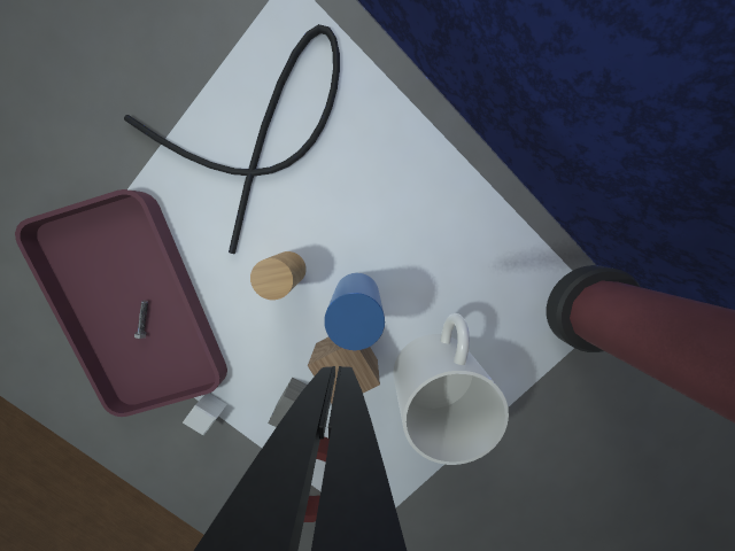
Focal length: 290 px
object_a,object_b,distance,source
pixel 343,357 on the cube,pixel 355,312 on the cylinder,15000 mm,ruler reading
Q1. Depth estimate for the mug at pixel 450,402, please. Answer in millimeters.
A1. 323 mm

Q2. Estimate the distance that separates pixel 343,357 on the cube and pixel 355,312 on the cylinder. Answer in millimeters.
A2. That 15000 mm doesn't fit this picture. I'd estimate 66 mm.

